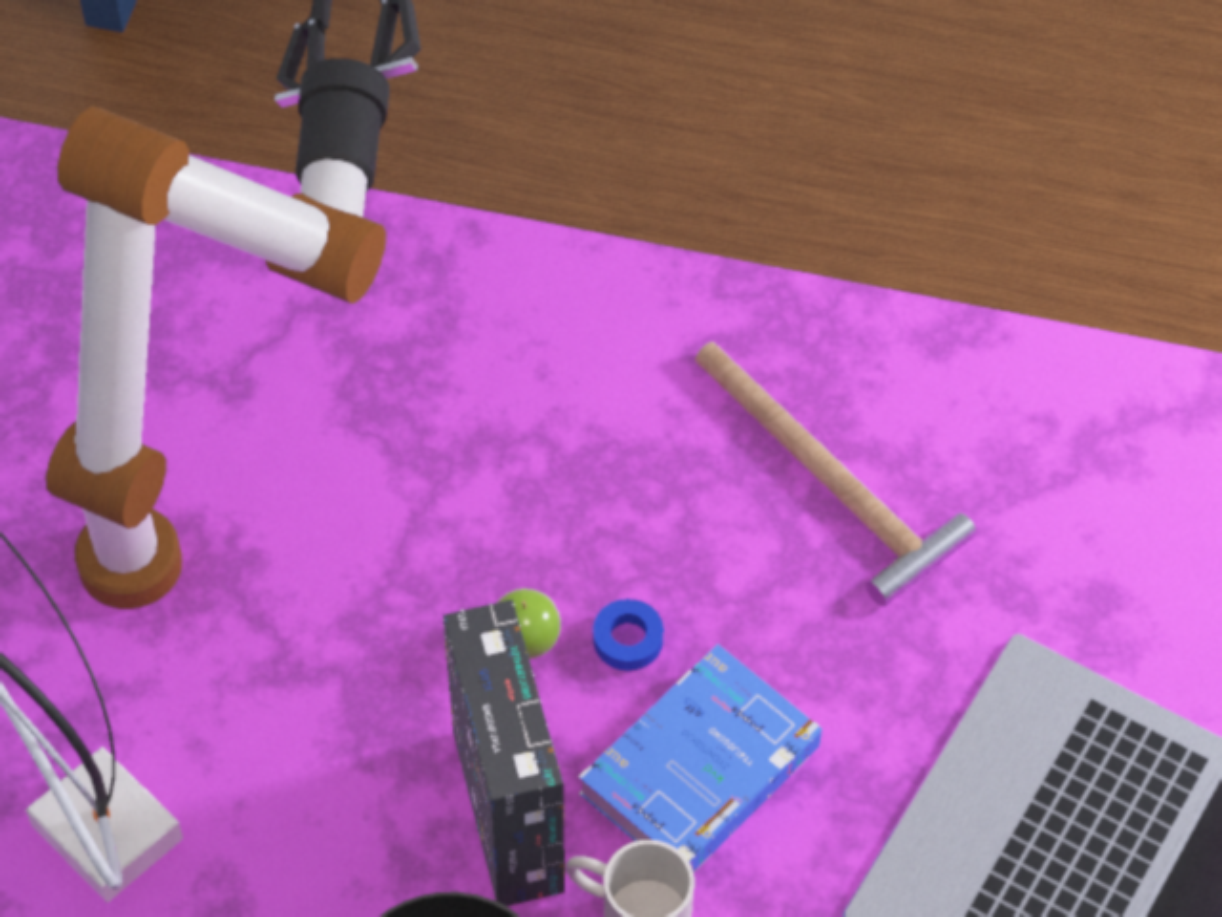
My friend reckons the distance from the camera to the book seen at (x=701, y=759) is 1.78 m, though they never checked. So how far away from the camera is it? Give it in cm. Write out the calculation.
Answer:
Actual size ≈ 12.4 cm
Edge pixels: (650, 710), (753, 813)
Size in the image = sqrt((753 - 650)^2 + (813 - 710)^2) = 146 px
Focal length ≈ 2840 px
Distance = focal length * actual size / size in the image = 2840 * 12.4 / 146 = 241.2 cm
